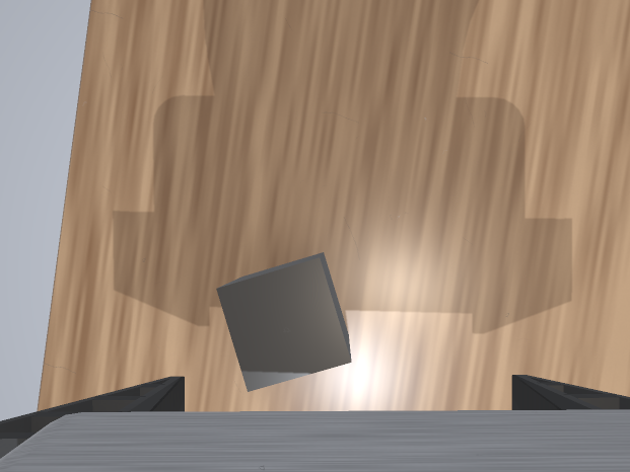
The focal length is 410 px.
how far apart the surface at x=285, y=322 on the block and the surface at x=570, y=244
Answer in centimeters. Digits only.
13.1
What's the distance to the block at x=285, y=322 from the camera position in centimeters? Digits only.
14.7
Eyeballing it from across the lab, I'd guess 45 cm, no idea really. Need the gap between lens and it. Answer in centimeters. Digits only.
14.7
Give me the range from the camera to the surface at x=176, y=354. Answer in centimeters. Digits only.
19
